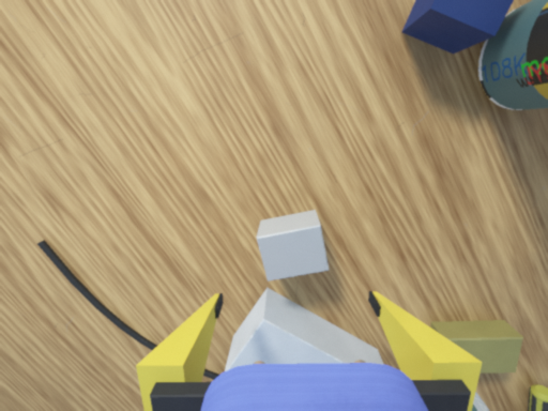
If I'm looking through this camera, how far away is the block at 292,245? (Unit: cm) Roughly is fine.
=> 19 centimetres.
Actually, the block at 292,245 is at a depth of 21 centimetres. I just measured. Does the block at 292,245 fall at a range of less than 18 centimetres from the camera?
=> No.
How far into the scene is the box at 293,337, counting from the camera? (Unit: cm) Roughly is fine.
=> 23 centimetres.
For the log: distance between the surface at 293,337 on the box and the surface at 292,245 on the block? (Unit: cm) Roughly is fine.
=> 8 centimetres.
